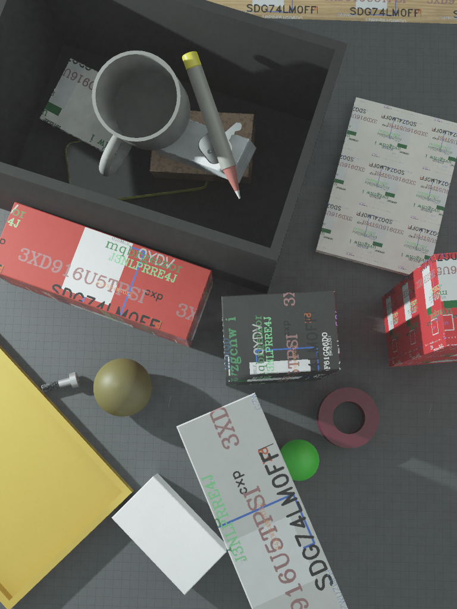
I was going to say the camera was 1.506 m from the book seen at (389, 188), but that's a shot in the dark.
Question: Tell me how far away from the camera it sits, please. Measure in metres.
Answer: 0.837 m

